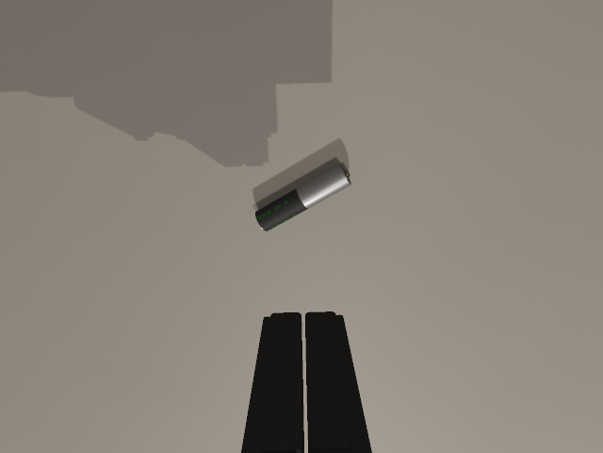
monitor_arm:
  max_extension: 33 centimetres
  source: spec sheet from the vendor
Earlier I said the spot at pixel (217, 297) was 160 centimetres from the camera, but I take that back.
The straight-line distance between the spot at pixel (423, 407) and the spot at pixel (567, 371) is 8.6 centimetres.
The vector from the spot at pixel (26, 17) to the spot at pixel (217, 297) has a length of 14.3 centimetres.
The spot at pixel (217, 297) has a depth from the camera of 22.6 centimetres.
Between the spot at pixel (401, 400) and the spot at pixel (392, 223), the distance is 12.4 centimetres.
